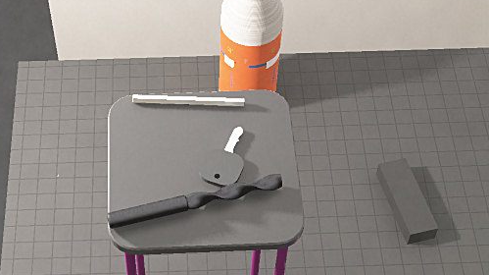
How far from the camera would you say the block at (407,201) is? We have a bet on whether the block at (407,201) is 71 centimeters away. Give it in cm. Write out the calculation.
Physical size ≈ 9.0 cm
Endpoints: (389, 161), (424, 239)
Size in the image = √((424 - 389)² + (239 - 161)²) = 85 px
Focal length ≈ 1000 px
Distance = focal length · physical size / size in the image = 1000 · 9.0 / 85 = 105.9 cm
